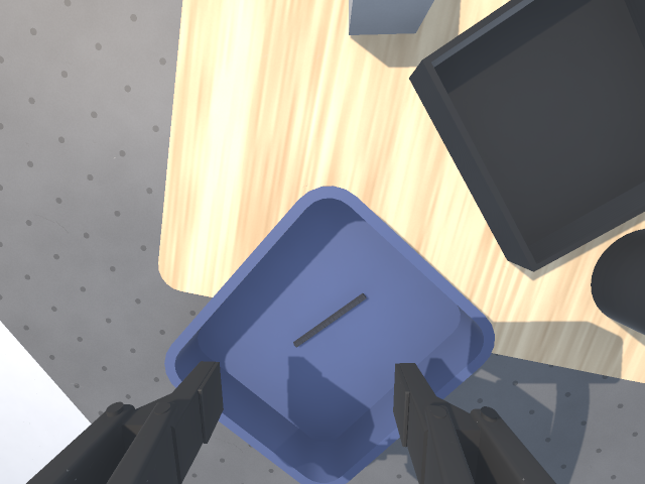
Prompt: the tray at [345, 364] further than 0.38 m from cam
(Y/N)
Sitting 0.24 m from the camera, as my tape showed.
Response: N

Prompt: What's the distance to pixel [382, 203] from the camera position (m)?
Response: 0.22 m

